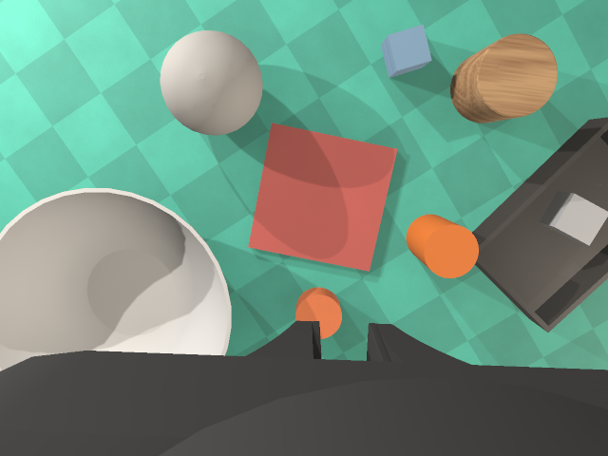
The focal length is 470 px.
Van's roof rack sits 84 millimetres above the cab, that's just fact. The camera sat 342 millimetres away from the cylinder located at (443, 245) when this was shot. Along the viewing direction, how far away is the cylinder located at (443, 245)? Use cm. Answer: 34.2 centimetres
